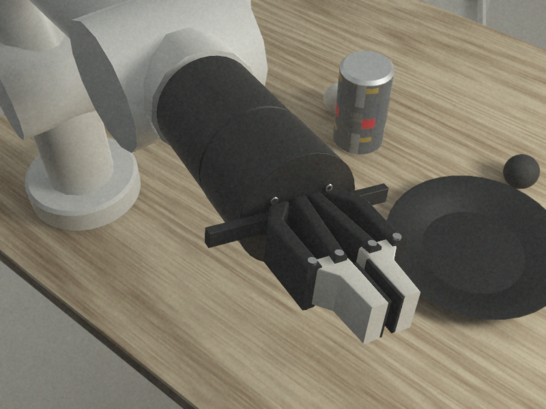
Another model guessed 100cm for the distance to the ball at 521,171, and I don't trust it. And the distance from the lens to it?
82cm
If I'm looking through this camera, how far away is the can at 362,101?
81.7cm
